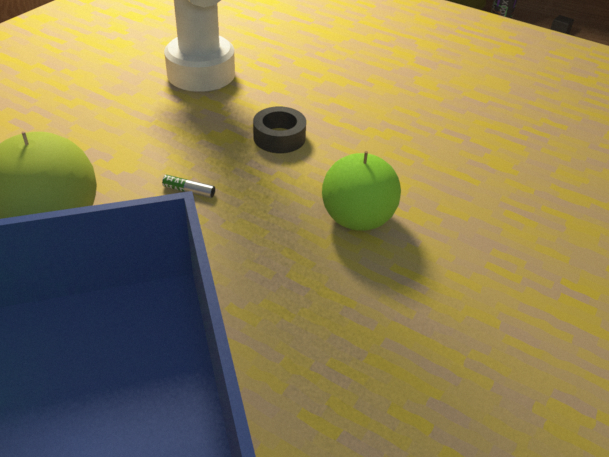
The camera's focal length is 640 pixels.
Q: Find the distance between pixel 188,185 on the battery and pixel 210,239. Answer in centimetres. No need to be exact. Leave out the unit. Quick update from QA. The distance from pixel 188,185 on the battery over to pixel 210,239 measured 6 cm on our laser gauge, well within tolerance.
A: 6
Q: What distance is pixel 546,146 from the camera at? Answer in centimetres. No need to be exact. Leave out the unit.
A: 61
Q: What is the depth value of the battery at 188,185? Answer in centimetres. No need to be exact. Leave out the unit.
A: 54
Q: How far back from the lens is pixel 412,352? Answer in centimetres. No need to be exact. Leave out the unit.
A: 43
